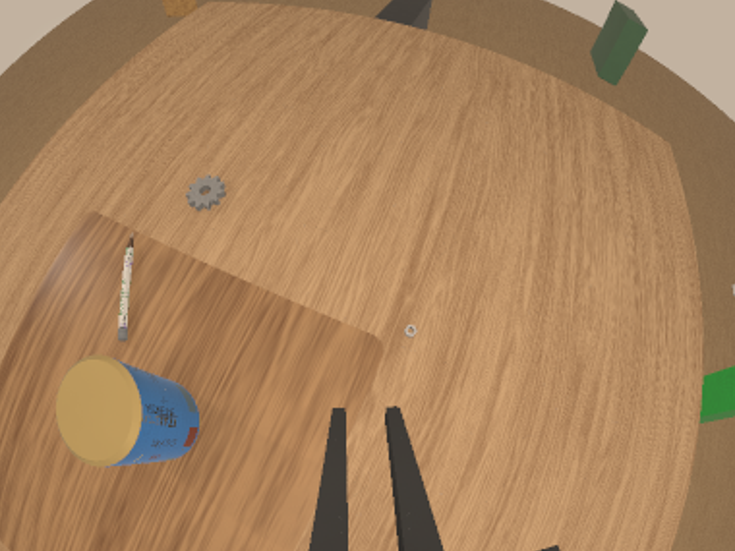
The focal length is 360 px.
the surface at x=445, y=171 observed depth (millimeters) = 401
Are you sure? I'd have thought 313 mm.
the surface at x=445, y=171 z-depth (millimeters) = 401
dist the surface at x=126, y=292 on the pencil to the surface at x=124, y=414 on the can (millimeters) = 178
